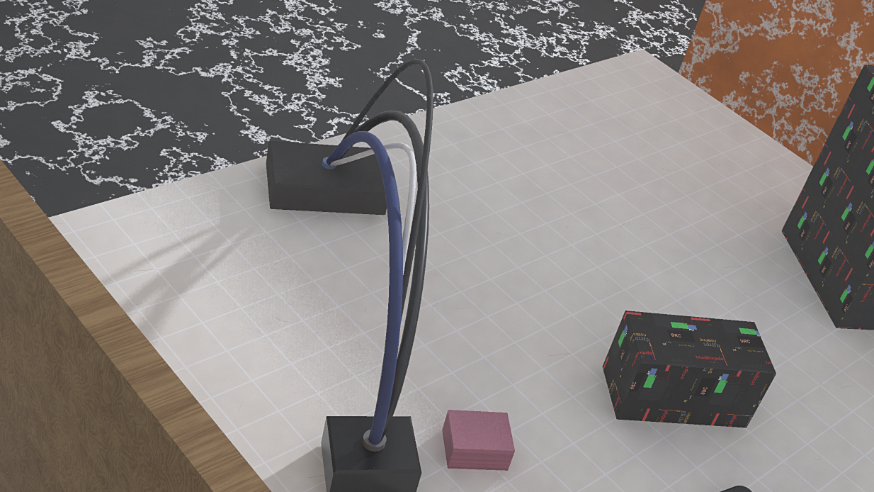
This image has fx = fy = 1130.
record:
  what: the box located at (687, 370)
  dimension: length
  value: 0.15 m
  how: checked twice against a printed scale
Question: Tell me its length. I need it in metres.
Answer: 0.15 m

